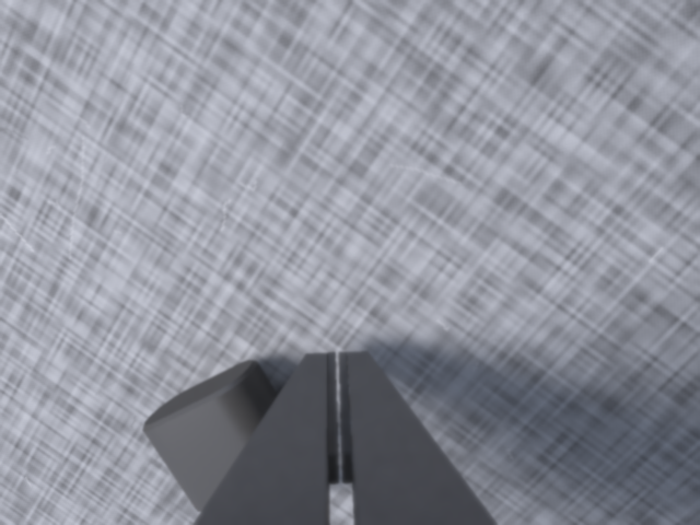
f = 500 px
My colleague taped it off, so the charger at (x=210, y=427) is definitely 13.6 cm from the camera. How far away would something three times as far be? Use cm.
40.8 cm
